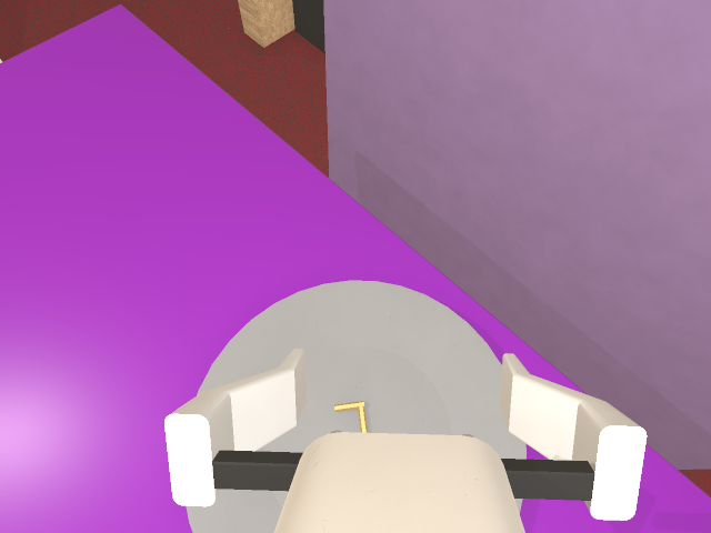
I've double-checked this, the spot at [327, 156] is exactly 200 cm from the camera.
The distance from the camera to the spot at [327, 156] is 200 cm.
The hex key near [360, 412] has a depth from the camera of 49.9 cm.
